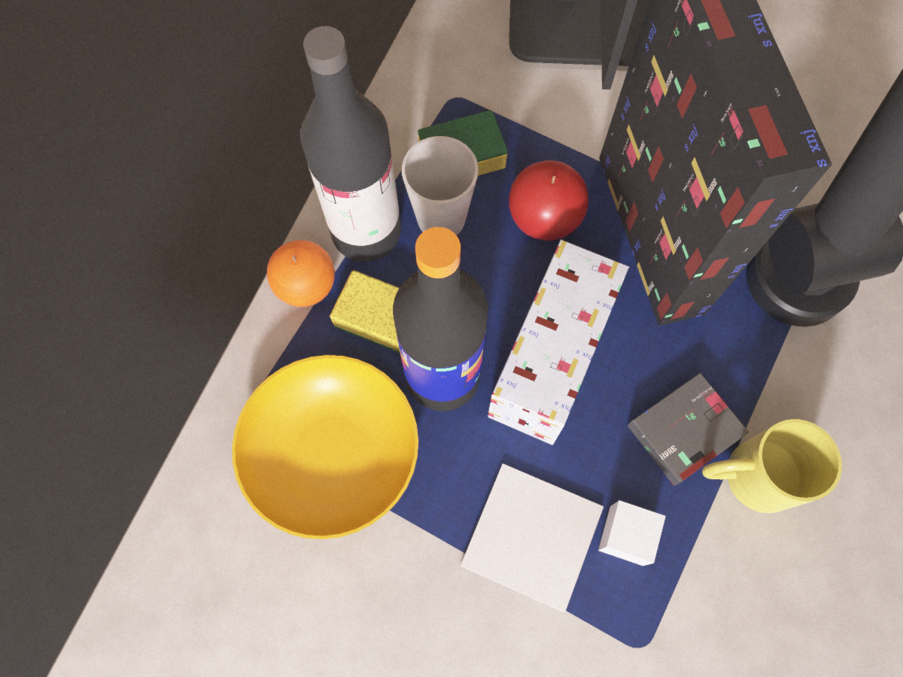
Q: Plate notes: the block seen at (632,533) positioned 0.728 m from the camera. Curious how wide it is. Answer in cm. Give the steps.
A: Depth ≈ 72.8 cm (from the question)
Edges: (605, 524), (658, 542)
Size in the image = √((658 - 605)² + (542 - 524)²) = 56 px
Focal length ≈ 800 px
Physical size = depth × size in the image / focal length = 72.8 × 56 / 800 = 5.1 cm
